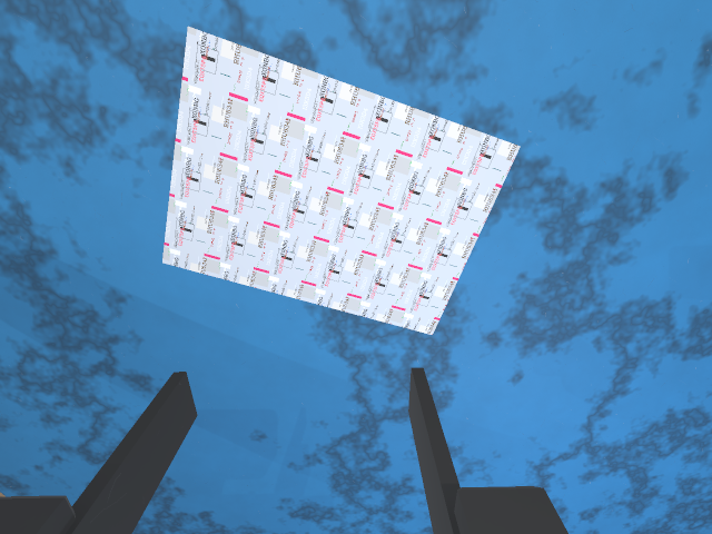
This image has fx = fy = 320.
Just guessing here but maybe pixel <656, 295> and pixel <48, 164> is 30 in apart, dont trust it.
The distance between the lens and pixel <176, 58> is 10.4 in.
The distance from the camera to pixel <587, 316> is 14.2 in.
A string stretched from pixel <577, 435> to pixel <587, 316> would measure 7.2 in.
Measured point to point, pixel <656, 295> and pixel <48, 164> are 24.5 in apart.
